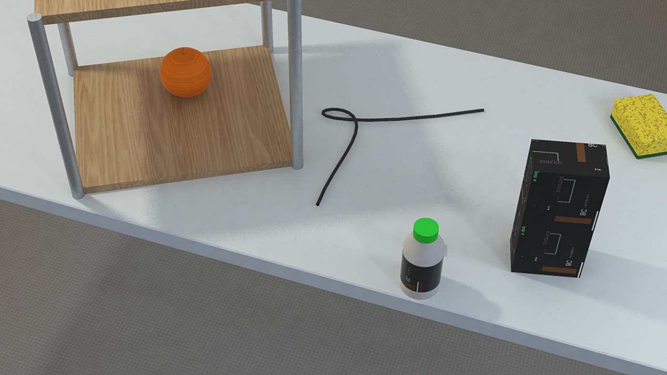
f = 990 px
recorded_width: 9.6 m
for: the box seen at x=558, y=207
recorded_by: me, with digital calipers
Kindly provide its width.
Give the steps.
9.6 m can't be right, so I'll go by the picture.
Depth ~ 119.0 cm
Opposite edges: (518, 199), (598, 216)
Size in pixels = sqrt((598 - 518)**2 + (216 - 199)**2) = 82 px
Physical size = depth * size in pixels / focal length = 119.0 * 82 / 990 = 9.9 cm
